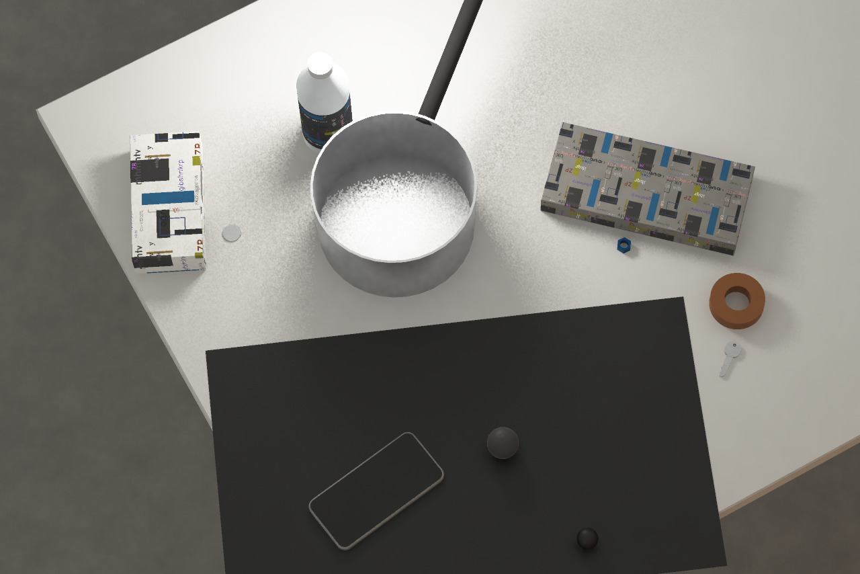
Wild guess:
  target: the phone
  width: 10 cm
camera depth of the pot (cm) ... 338
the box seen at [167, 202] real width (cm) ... 9
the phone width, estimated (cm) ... 7
